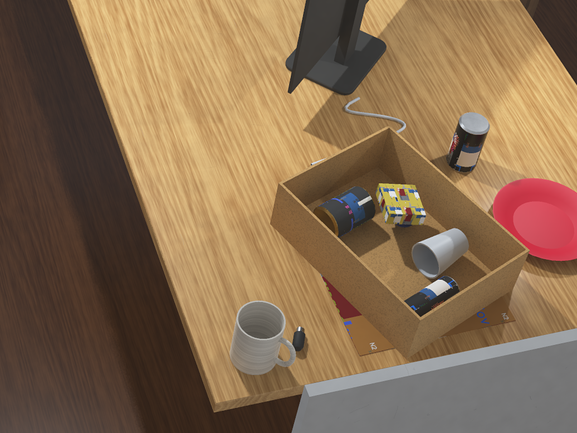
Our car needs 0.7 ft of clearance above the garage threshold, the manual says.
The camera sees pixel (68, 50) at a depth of 13.7 ft.
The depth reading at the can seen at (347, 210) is 8.5 ft.
